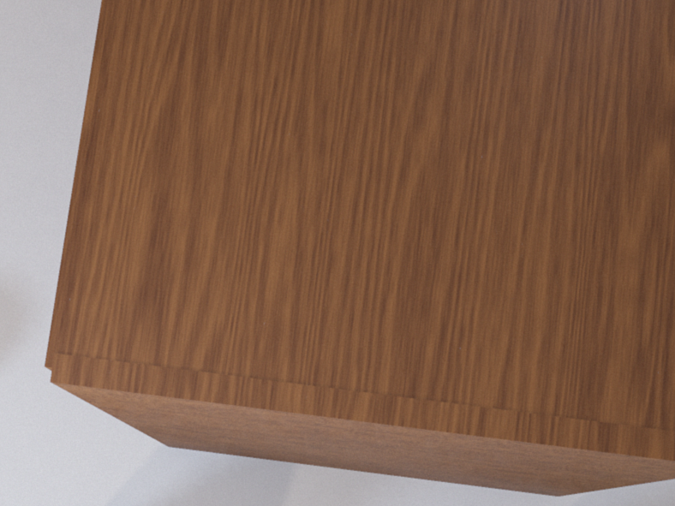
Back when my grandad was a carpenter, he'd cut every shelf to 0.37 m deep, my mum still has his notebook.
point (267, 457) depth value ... 1.14 m
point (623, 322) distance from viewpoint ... 0.67 m
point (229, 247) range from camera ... 0.68 m
